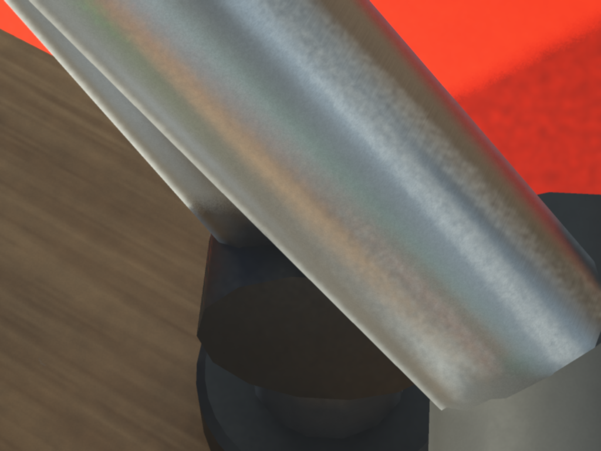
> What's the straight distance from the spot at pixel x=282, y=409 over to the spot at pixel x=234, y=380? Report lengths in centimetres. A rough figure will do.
roughly 3 centimeters
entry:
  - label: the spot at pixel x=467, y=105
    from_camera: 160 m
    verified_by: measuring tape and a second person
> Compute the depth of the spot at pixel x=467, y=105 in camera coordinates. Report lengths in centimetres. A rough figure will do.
That 160 m doesn't fit this picture. I'd estimate 164 centimeters.
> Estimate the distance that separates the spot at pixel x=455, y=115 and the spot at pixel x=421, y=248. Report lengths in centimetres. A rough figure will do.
roughly 4 centimeters
